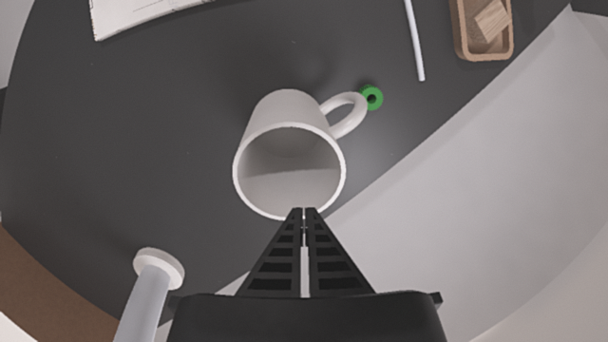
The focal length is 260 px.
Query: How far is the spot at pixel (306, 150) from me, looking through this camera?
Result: 27.8 cm
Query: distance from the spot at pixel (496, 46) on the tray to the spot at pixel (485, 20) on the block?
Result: 6.1 cm
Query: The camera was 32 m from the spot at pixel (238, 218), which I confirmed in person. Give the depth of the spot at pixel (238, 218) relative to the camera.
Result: I think there's been a mix-up: it looks like 32.4 cm, not 32 m.
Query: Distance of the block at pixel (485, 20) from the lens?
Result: 18.5 cm
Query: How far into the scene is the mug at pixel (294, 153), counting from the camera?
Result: 27.9 cm
